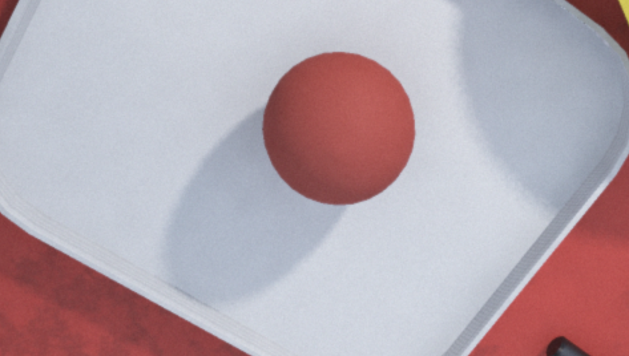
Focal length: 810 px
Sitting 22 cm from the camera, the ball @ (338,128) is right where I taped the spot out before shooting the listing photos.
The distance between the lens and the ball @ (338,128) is 22 cm.
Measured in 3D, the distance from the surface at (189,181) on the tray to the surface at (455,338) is 11 cm.
